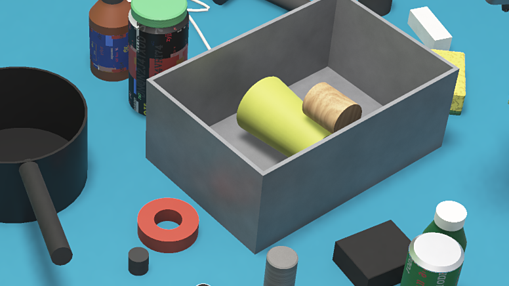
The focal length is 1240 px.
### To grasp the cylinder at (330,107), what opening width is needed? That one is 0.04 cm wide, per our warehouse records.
Roughly 0.04 meters. The 0.04 cm figure must have the wrong number or unit.

